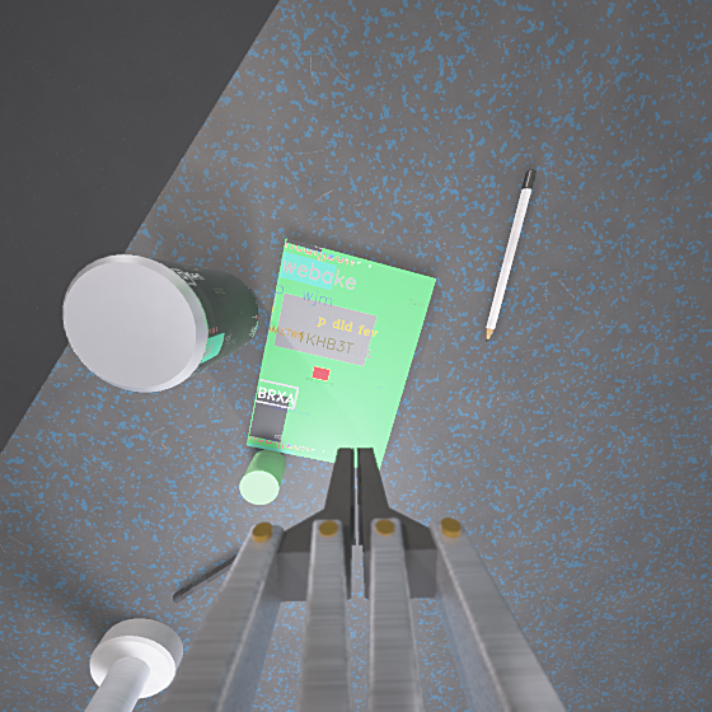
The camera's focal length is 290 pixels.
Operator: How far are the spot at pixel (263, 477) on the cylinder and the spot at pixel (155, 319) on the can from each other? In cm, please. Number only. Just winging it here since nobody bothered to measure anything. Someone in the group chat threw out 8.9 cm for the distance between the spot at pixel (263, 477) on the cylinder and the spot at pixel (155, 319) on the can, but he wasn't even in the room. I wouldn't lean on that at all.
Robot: 16.5
